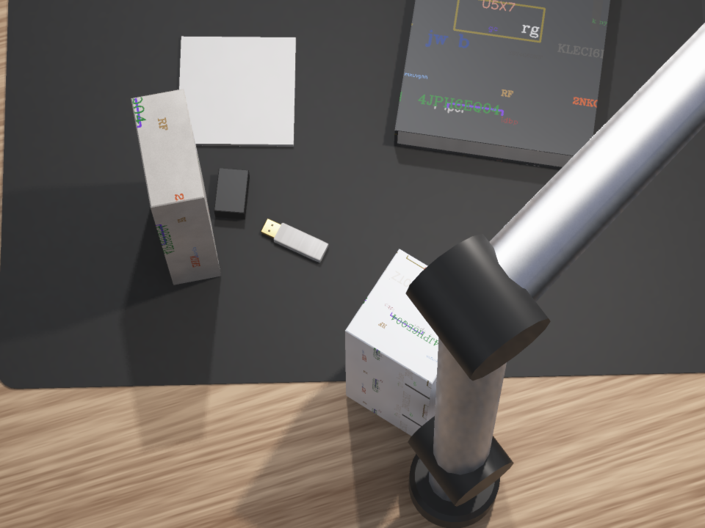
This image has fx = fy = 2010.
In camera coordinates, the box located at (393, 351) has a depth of 137.6 cm.
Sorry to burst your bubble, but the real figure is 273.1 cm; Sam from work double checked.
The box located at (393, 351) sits 273.1 cm from the camera.
